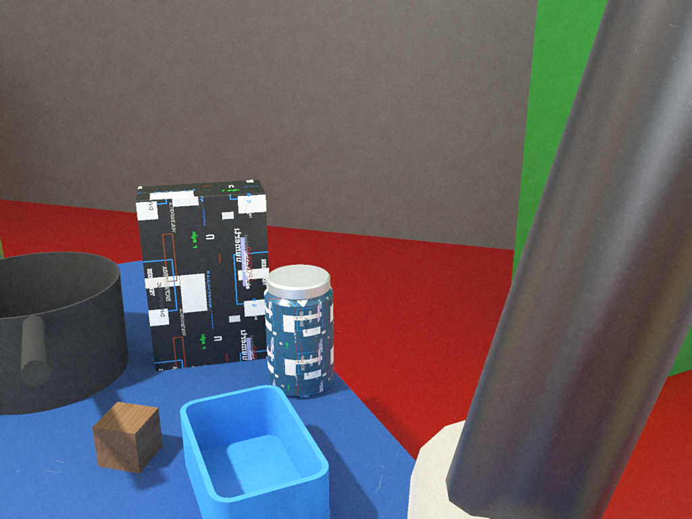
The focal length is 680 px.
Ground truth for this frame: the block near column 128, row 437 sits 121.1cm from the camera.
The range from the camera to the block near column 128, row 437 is 121.1cm.
